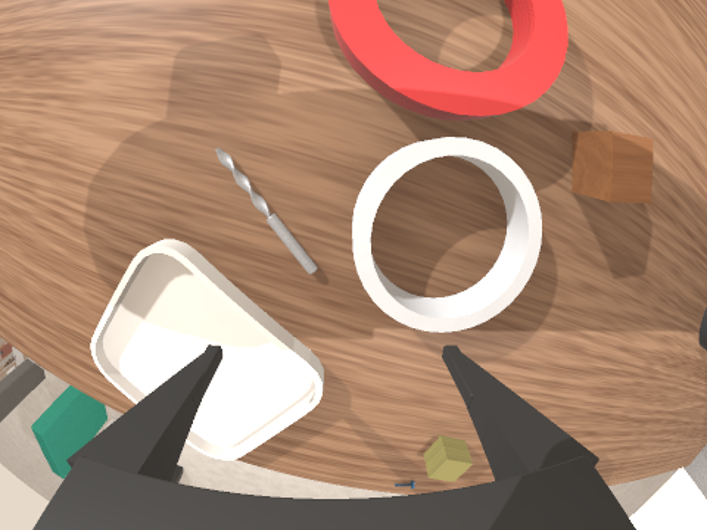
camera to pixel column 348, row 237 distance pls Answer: About 164 mm
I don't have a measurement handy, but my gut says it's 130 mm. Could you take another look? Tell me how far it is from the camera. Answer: About 164 mm
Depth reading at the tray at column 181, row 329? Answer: About 178 mm
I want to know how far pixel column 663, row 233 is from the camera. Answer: About 164 mm
